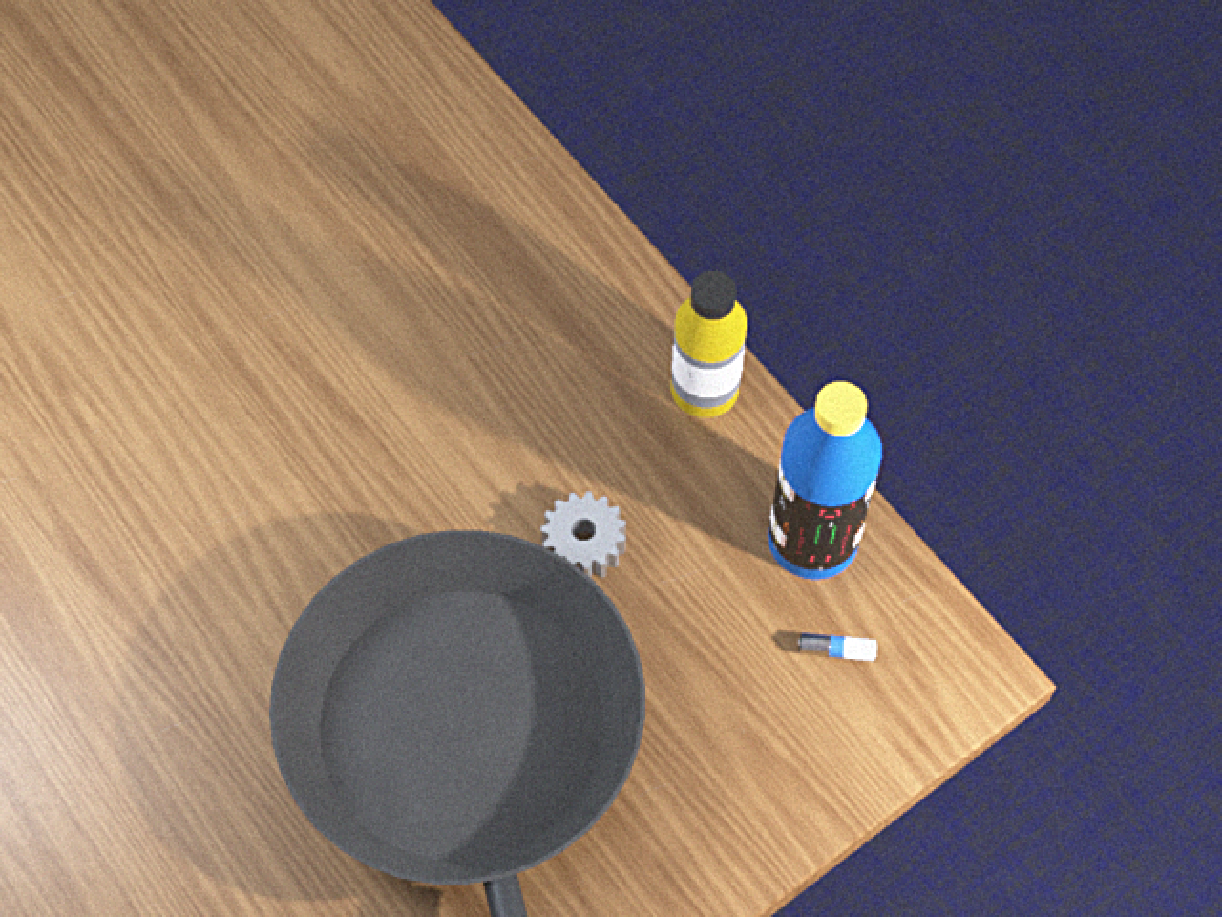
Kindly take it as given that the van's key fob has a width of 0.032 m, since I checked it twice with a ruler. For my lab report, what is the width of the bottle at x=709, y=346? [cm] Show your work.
Depth ≈ 140.3 cm
Edges: (675, 342), (744, 347)
Apparent size = √((744 − 675)² + (347 − 342)²) = 69 px
Focal length ≈ 2090 px
Real size = depth × apparent size / focal length = 140.3 × 69 / 2090 = 4.6 cm
